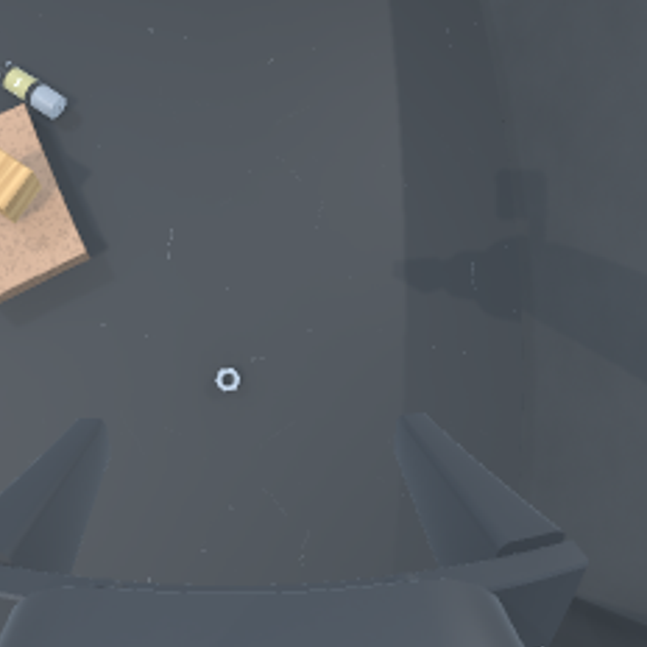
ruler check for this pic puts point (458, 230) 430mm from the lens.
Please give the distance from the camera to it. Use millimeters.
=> 430
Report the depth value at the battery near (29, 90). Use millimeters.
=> 312
